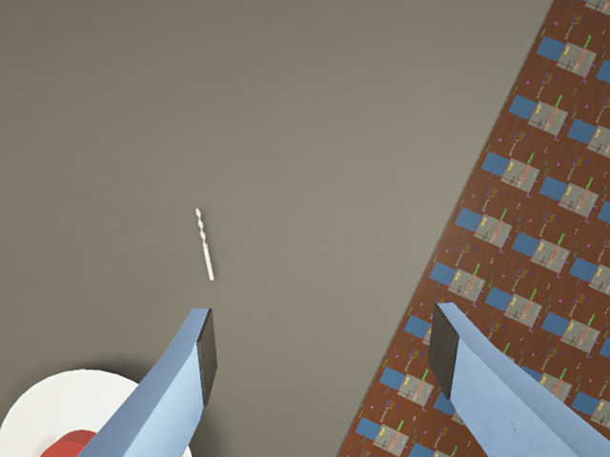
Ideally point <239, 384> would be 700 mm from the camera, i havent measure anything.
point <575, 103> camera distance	1179 mm.
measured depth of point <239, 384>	353 mm.
